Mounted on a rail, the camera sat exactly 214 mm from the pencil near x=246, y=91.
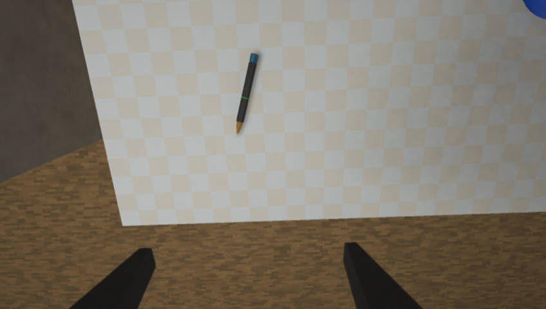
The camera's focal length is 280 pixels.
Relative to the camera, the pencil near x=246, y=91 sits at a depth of 214 mm.
